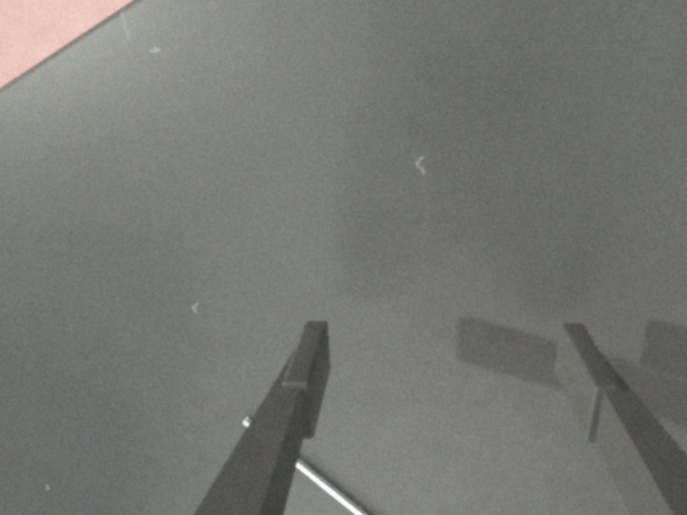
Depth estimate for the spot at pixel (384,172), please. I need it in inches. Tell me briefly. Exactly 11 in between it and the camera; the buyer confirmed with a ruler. Depth: 11 in.
